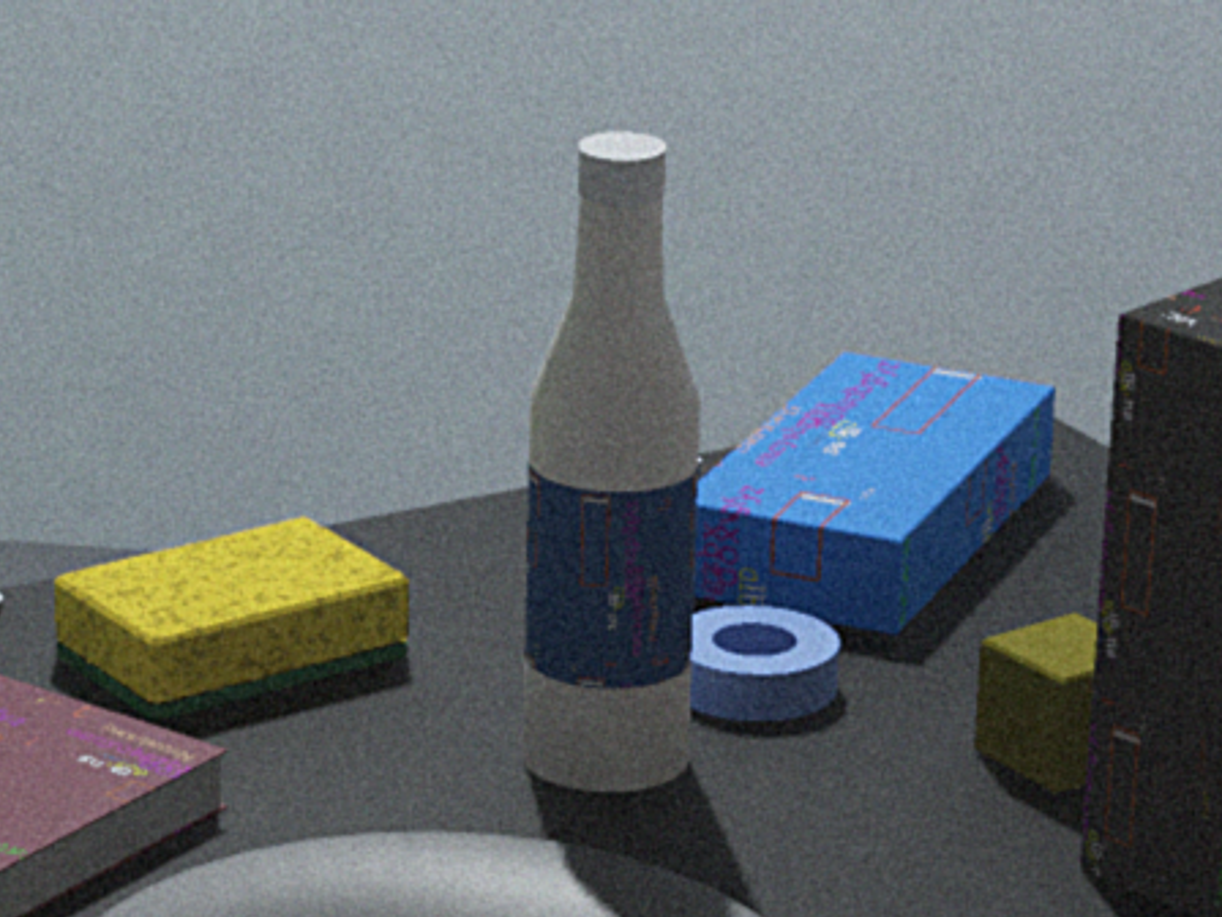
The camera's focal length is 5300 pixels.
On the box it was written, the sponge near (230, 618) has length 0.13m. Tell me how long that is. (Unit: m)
0.13m
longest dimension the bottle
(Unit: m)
0.23m
